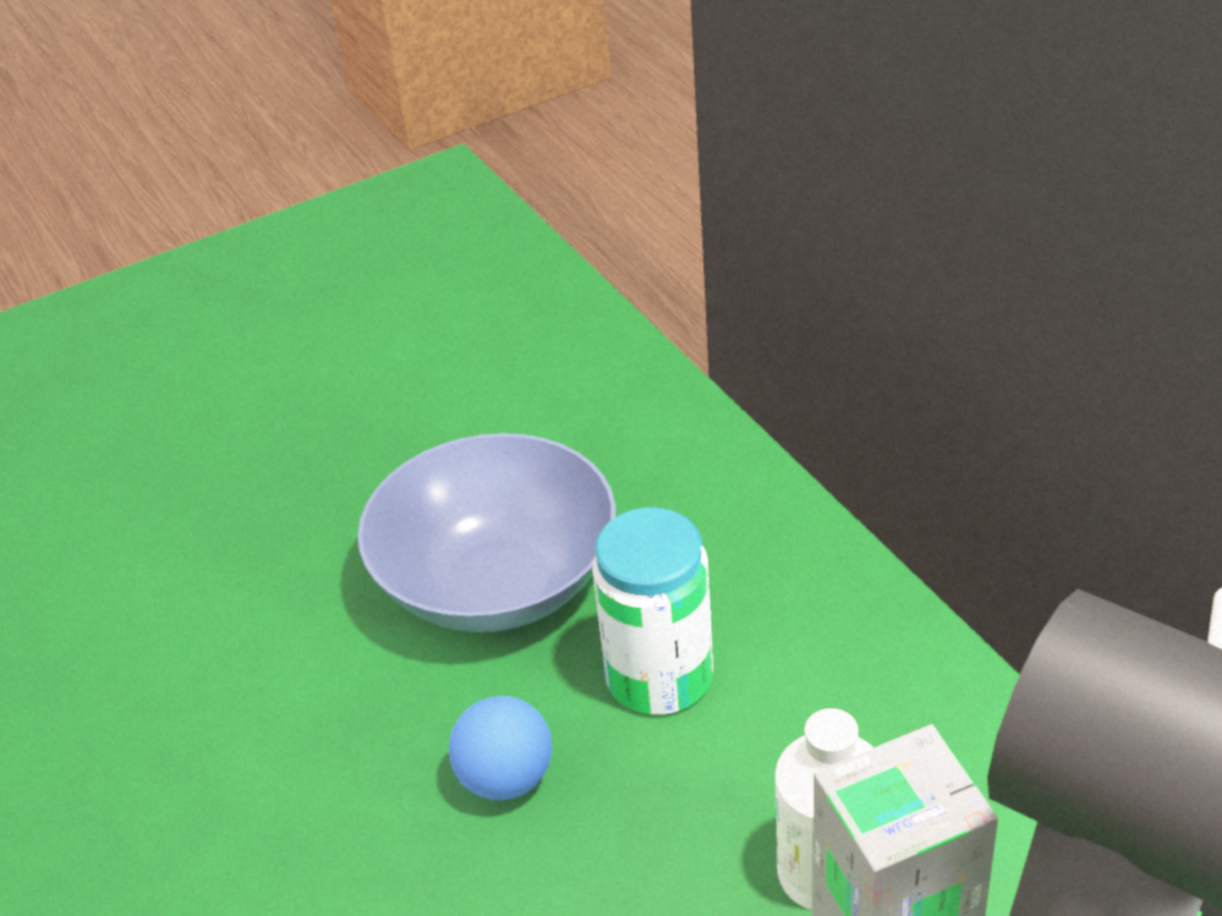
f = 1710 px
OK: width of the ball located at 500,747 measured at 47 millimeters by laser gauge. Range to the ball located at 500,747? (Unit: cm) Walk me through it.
Physical size ≈ 4.7 cm (given)
Endpoints: (449, 748), (551, 748)
Apparent size = 551 − 449 = 102 px
Distance from the camera = focal length × physical size ÷ apparent size = 1710 × 4.7 ÷ 102 = 78.8 cm
